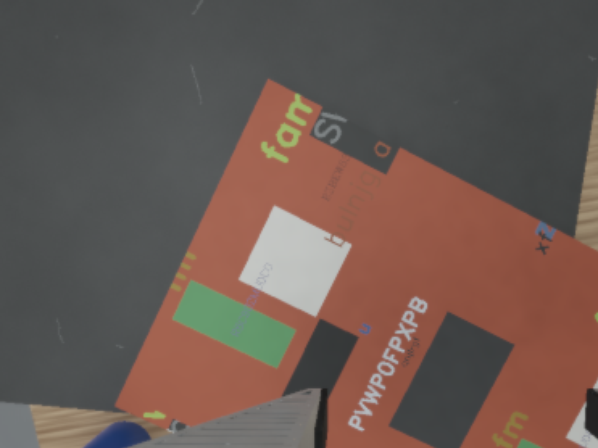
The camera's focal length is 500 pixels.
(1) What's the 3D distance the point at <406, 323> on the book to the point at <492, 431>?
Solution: 6.3 centimeters.
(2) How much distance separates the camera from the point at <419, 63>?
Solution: 22.5 centimeters.
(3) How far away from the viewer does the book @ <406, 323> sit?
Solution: 21 centimeters.
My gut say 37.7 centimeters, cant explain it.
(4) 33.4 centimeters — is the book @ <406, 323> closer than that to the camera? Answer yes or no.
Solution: Yes.
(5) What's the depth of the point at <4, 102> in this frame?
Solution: 24 centimeters.
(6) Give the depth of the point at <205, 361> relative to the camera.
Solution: 21.7 centimeters.
